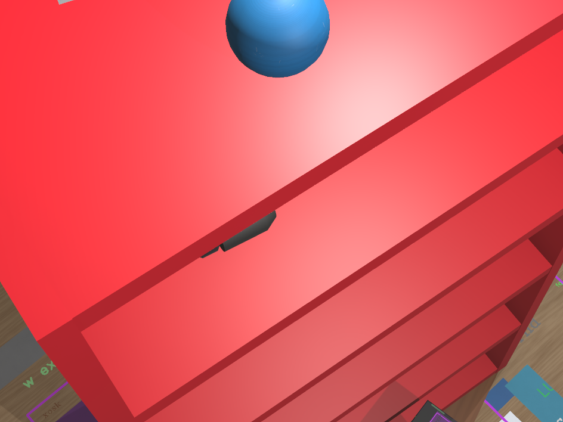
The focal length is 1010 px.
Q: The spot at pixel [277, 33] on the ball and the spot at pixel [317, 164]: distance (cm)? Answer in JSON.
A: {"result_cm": 5.1}
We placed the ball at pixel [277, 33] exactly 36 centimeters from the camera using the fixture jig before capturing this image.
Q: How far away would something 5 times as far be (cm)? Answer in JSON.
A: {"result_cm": 180}
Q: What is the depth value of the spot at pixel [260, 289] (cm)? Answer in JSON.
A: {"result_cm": 49.5}
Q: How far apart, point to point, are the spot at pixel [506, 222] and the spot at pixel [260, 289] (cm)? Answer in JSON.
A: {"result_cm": 22.4}
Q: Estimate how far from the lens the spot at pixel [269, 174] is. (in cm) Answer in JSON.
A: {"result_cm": 37.3}
